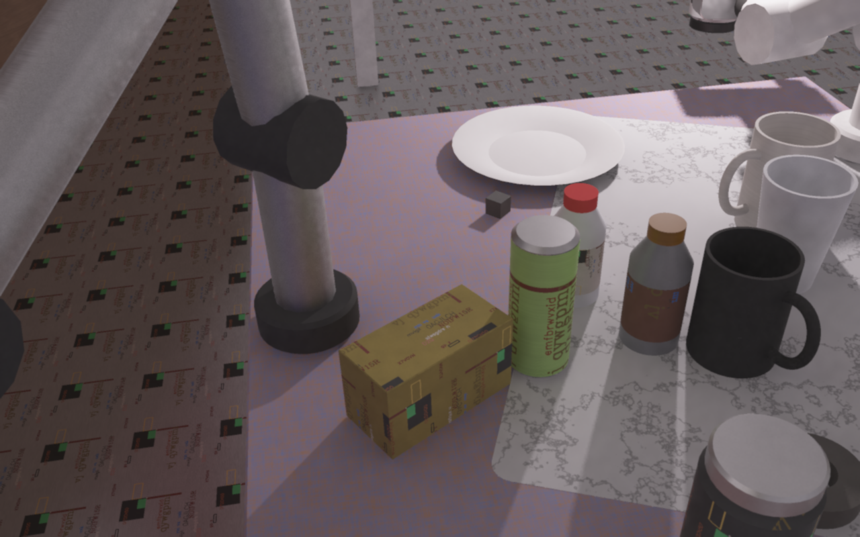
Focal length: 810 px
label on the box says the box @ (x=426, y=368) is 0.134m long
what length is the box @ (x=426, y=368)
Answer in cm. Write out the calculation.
Physical size = 13.4 cm (as stated)
Answer: 13.4 cm
